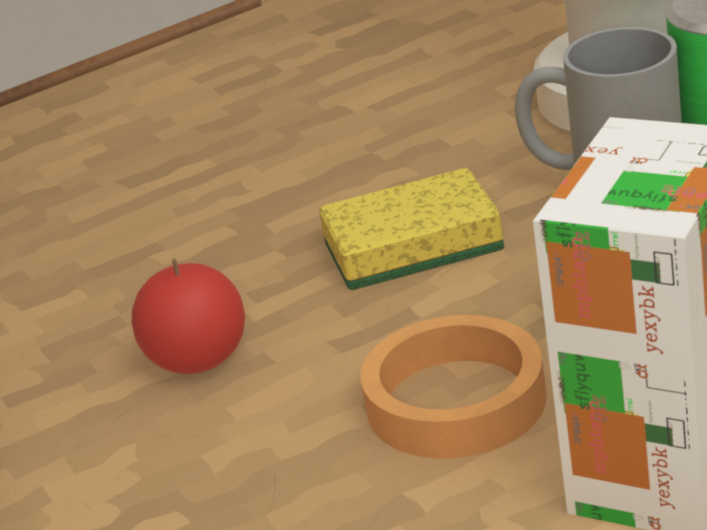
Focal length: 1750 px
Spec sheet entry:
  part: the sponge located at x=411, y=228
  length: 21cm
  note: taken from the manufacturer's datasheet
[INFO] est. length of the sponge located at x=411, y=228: 21cm
